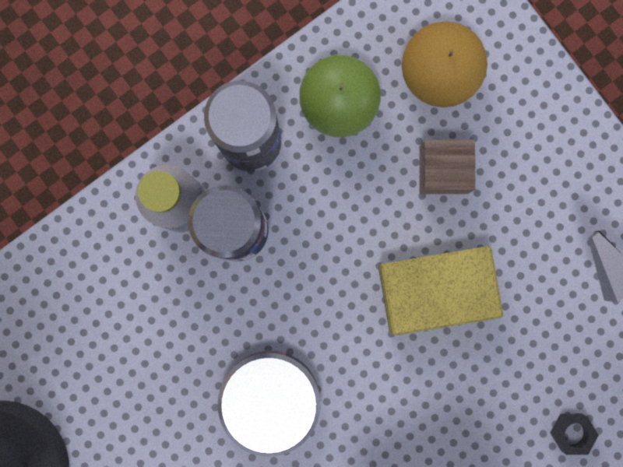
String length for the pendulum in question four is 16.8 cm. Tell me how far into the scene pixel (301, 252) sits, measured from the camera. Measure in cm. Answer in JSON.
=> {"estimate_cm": 81.9}
